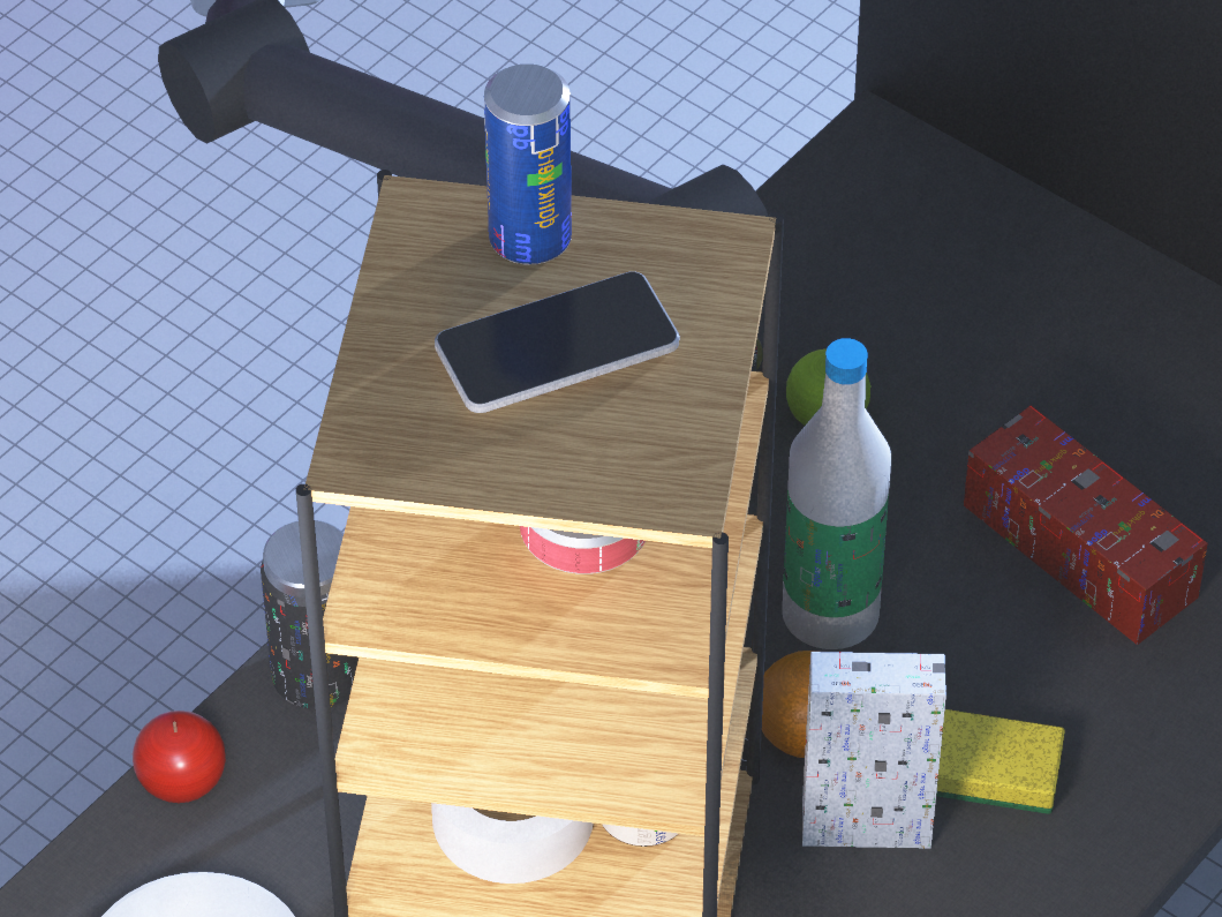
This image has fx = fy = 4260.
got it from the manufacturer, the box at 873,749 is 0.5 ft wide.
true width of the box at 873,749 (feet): 0.5
